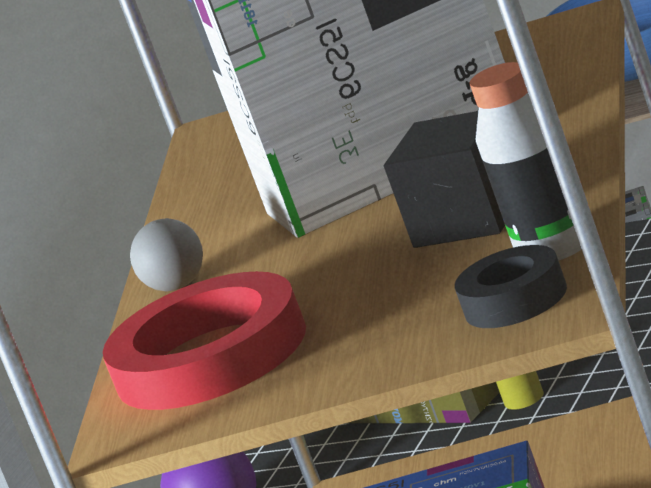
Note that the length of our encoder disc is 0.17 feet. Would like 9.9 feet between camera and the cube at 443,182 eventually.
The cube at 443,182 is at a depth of 6.3 feet.
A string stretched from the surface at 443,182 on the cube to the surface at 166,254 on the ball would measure 0.6 feet.
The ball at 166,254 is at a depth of 6.5 feet.
